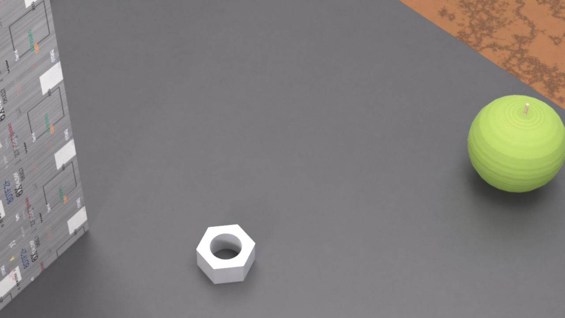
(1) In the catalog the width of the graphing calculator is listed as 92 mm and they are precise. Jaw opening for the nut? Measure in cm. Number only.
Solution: 4.4
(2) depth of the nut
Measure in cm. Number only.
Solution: 92
